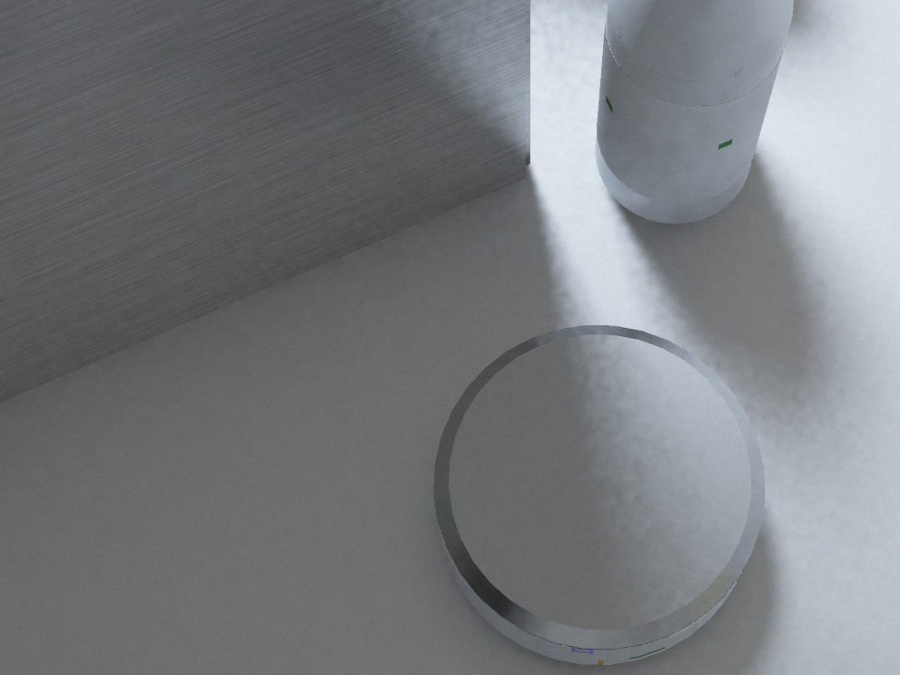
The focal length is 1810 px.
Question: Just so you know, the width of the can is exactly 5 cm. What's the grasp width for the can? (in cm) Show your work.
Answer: Actual size ≈ 5.0 cm (your figure)
No estimate is needed, so the answer is 5.0 cm.
